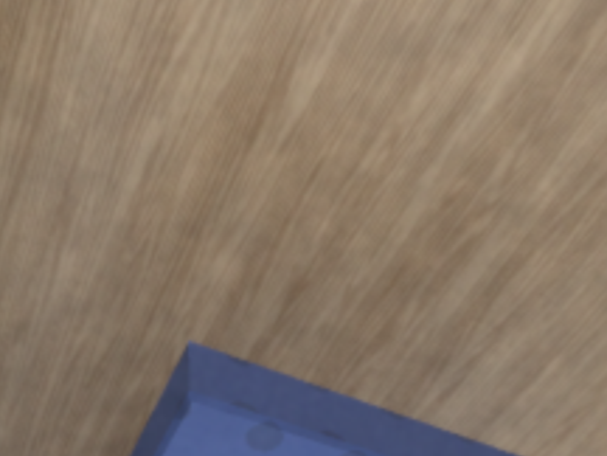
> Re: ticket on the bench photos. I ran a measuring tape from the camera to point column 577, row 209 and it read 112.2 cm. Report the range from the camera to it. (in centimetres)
112.2 cm.
